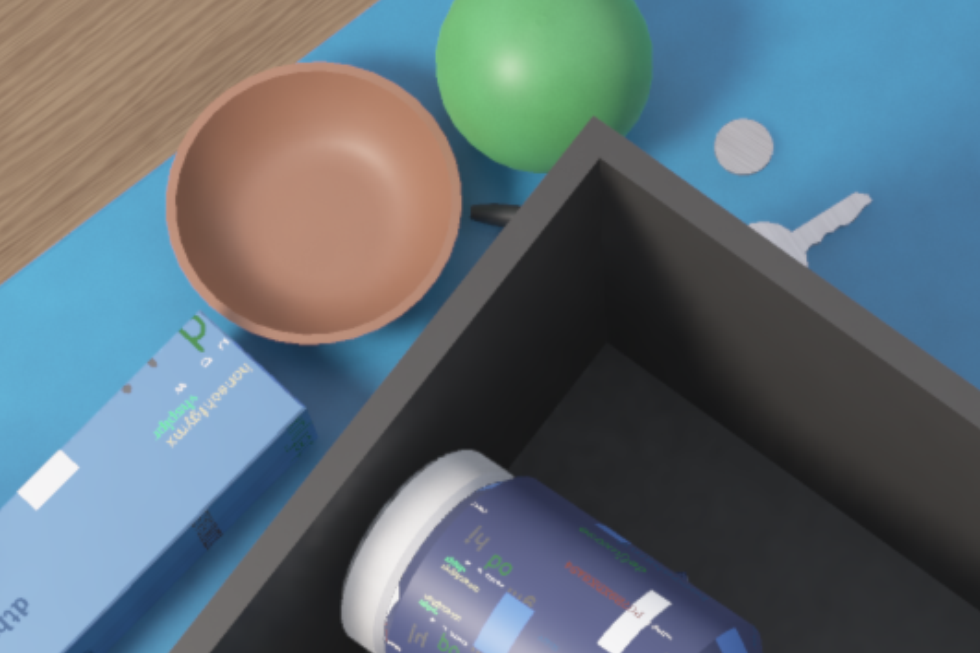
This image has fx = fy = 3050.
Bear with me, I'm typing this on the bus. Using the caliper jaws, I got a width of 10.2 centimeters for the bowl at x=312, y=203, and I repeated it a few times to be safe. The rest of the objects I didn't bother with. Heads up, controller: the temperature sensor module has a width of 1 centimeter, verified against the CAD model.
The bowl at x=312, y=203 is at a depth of 108.2 centimeters.
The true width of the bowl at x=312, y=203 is 10.2 centimeters.
